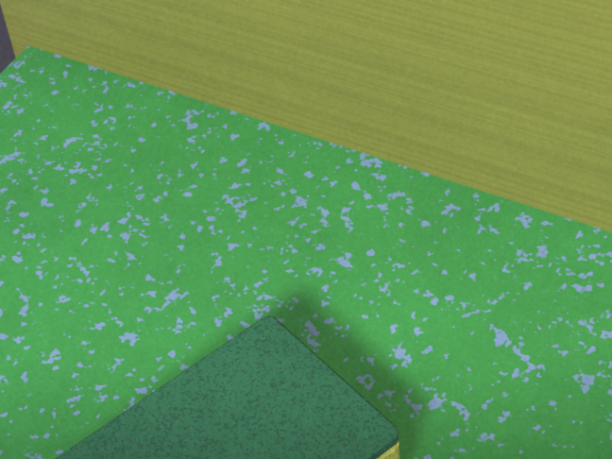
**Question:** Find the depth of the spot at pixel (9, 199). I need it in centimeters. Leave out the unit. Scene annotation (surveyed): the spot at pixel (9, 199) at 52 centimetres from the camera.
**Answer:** 52

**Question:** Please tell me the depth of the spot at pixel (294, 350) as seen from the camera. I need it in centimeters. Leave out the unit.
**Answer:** 42.2

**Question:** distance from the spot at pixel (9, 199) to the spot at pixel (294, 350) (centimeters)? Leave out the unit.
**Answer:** 15

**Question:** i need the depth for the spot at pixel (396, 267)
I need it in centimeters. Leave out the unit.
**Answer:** 48.3

